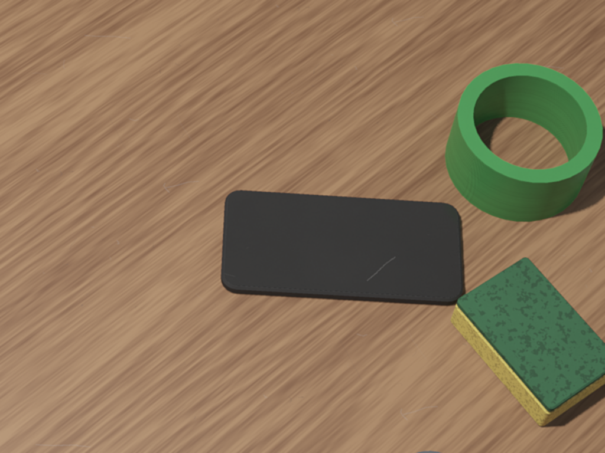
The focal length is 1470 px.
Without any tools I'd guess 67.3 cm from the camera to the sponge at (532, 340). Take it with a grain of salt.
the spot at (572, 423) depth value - 91 cm
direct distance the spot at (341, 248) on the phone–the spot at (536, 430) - 16.9 cm
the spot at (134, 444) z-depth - 87.7 cm
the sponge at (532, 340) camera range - 90.5 cm
